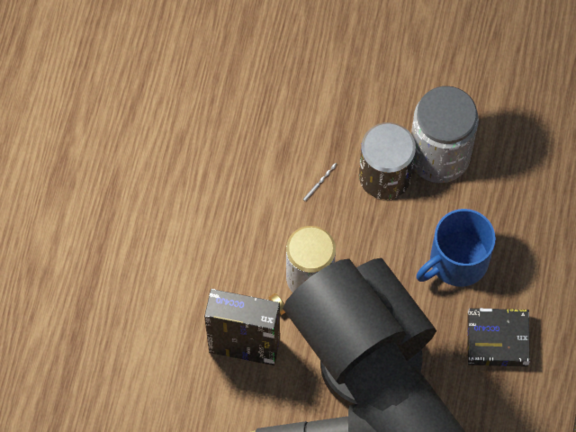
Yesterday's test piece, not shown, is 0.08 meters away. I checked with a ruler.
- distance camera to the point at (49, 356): 2.7 meters
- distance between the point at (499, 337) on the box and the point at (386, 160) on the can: 0.28 meters
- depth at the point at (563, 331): 2.71 meters
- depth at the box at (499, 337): 2.68 meters
